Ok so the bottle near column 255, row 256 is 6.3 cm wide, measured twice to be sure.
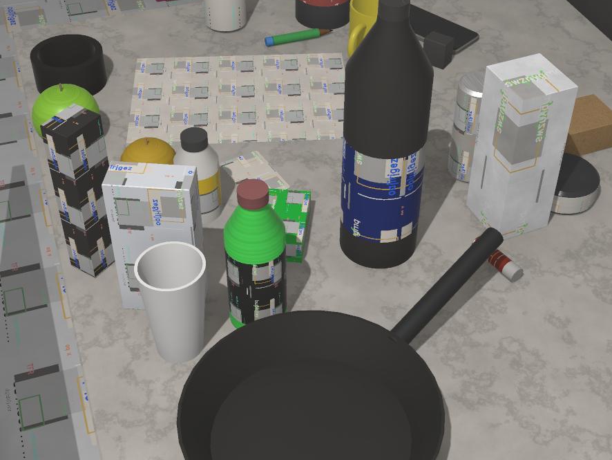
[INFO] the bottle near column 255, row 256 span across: 6.3 cm.
